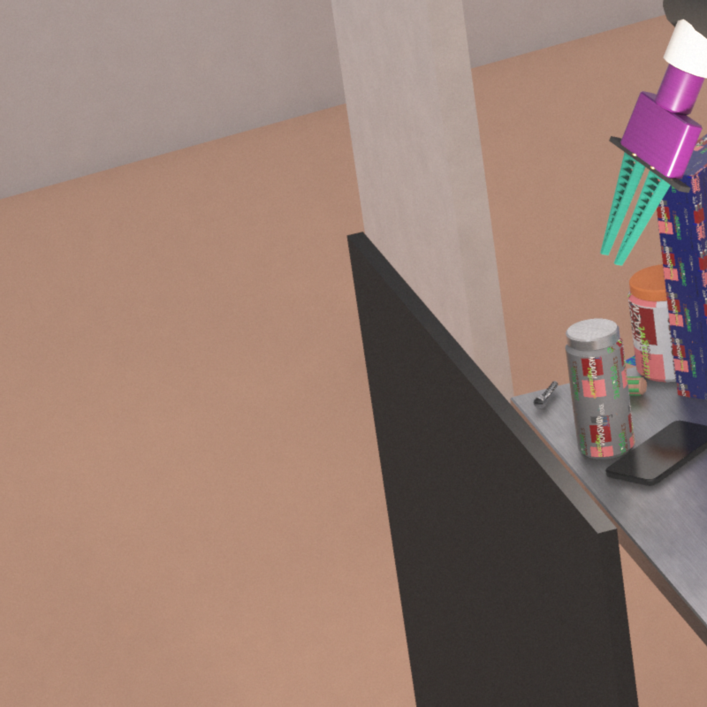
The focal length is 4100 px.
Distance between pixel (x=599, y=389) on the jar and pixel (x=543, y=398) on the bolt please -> 0.6 feet
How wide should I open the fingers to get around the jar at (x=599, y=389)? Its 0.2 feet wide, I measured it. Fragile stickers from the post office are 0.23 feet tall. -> 0.2 feet
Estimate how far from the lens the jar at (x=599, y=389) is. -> 14.4 feet
